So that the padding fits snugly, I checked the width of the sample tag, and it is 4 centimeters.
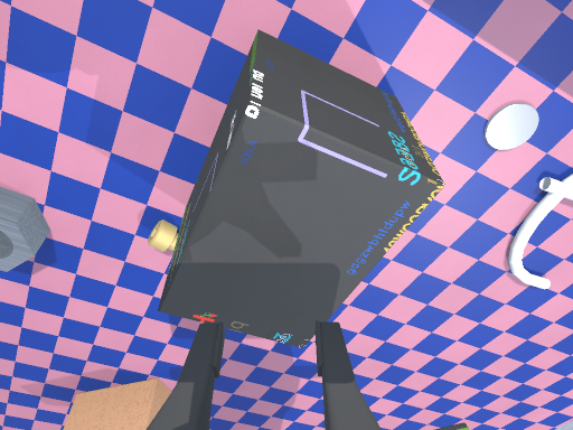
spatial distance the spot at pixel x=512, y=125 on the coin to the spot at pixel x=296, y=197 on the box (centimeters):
12.4
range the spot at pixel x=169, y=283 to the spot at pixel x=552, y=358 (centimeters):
31.6
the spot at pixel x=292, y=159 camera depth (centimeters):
12.1
